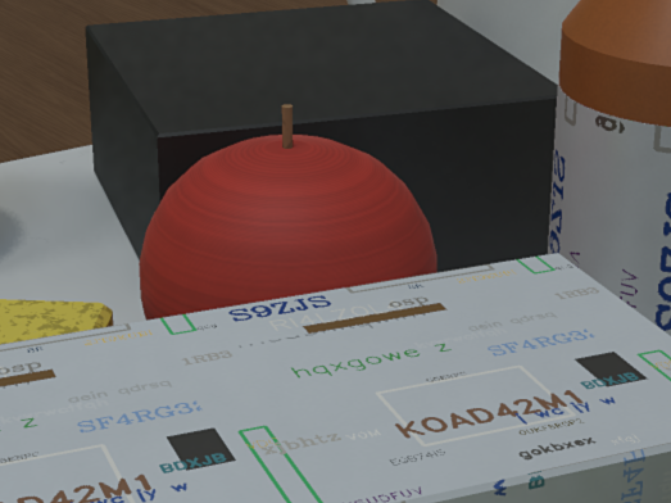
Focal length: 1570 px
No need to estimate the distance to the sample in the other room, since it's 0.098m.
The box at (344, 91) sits 0.458m from the camera.
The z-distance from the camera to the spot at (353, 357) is 0.252m.
